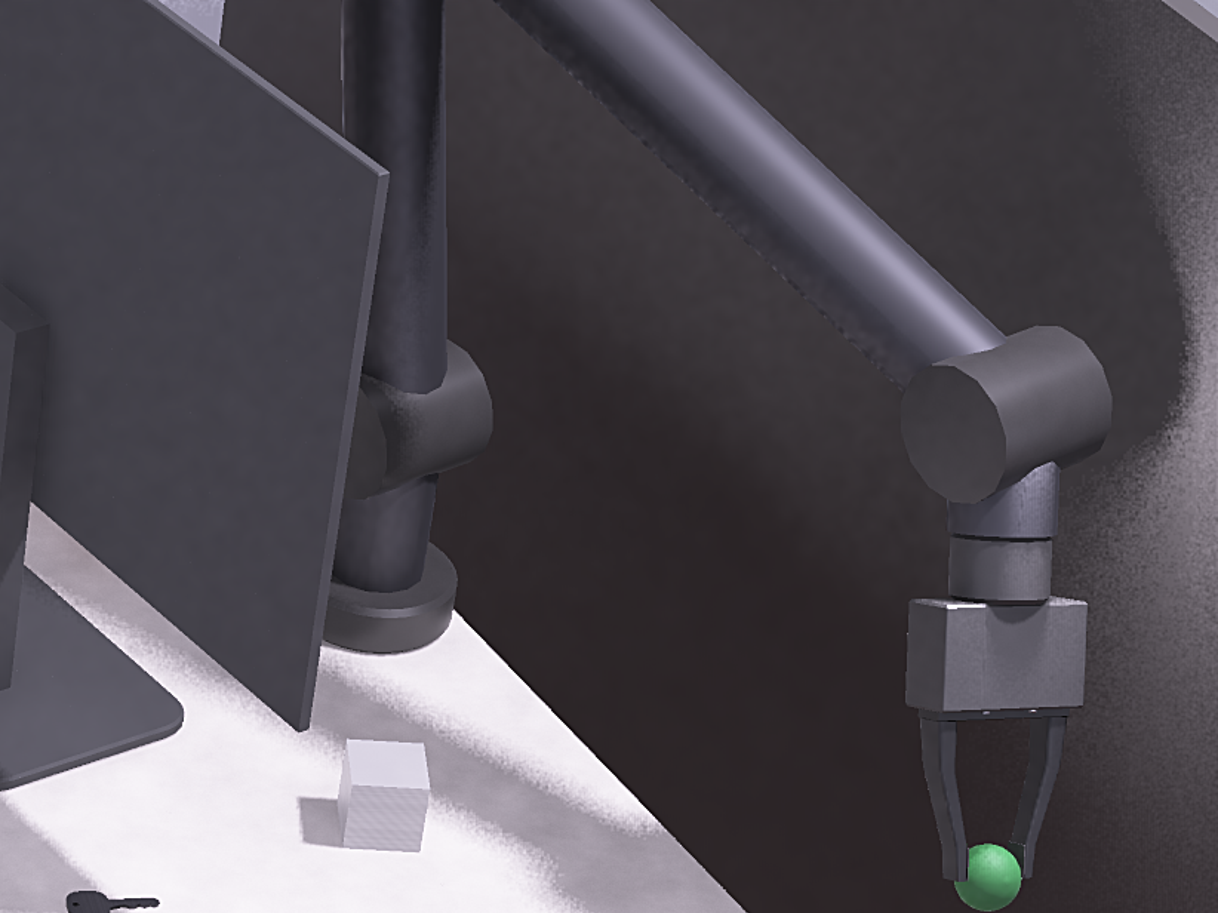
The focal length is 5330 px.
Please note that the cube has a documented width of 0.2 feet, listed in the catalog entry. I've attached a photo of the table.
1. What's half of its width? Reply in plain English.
That would be 0.1 feet.
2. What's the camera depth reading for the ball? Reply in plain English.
11.4 feet from the camera.
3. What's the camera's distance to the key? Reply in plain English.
It's 11.7 feet away.
